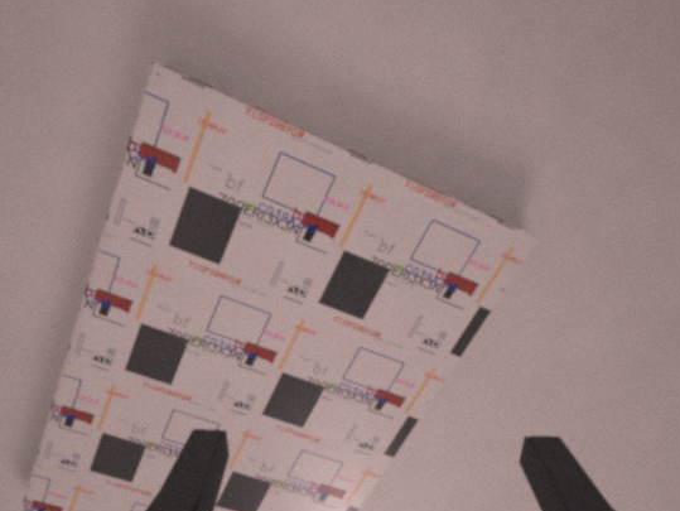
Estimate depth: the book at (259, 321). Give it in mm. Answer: 166 mm
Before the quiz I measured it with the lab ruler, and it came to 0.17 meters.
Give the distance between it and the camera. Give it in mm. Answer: 170 mm
